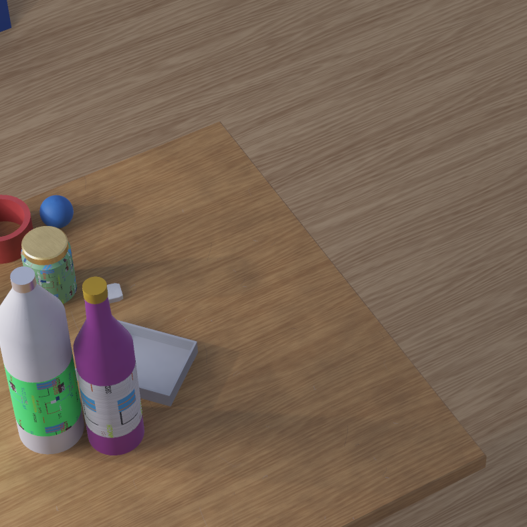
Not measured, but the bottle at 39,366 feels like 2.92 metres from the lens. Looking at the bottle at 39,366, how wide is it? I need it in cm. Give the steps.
Distance from the camera ~ 233.0 cm
Endpoints: (4, 365), (72, 354)
Size in pixels = sqrt((72 - 4)**2 + (365 - 354)**2) = 69 px
Focal length ~ 1840 px
True size = distance from the camera * size in pixels / focal length = 233.0 * 69 / 1840 = 8.7 cm
